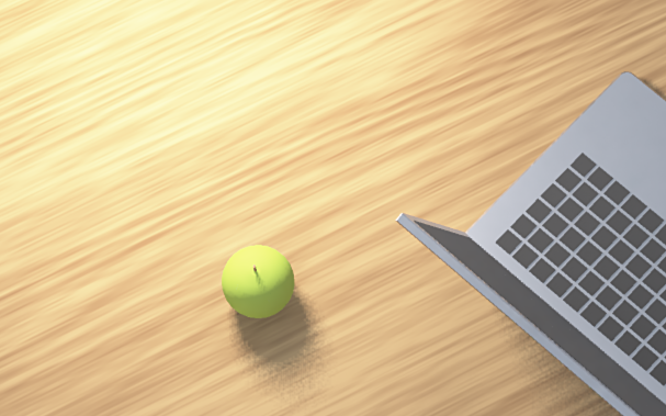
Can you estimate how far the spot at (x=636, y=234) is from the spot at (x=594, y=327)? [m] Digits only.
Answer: 0.09
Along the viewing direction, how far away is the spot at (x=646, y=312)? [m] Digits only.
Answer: 1.91
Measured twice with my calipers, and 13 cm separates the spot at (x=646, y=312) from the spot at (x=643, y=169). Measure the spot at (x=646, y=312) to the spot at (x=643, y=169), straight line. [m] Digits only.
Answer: 0.13
